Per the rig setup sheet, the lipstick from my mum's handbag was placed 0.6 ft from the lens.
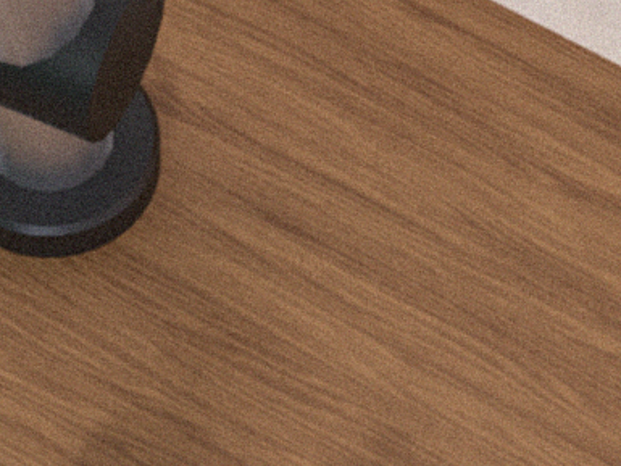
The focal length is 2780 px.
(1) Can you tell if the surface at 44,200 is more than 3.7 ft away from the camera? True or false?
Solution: true
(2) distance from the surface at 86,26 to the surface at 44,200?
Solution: 0.5 ft
